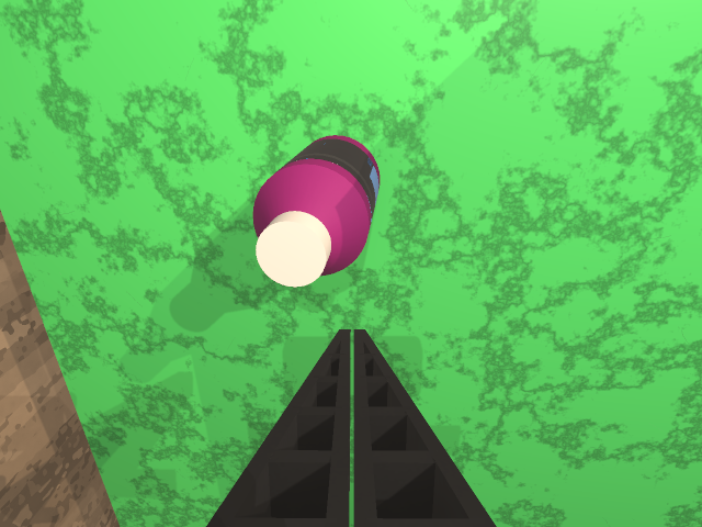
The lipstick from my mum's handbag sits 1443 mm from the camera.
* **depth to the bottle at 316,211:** 185 mm
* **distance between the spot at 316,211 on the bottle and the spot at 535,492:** 366 mm
